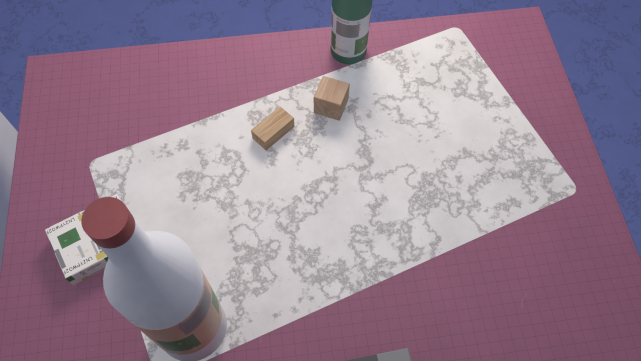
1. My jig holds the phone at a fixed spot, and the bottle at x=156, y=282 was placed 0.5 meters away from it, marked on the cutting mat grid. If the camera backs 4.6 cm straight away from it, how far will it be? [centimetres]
54.6 cm
